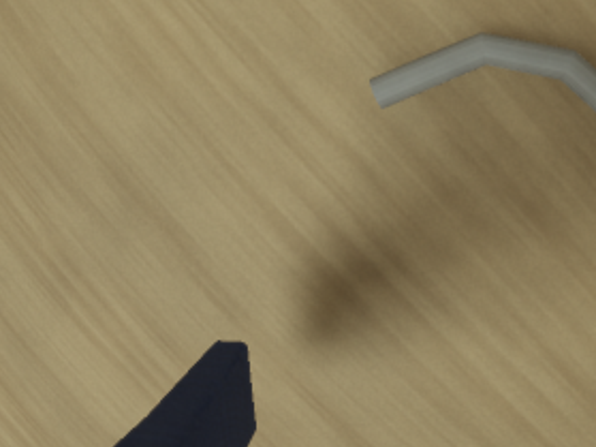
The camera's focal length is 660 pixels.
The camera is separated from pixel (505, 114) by 5 inches.
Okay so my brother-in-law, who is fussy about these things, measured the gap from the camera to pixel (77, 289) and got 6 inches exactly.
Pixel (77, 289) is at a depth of 6 inches.
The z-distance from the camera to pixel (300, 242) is 5 inches.
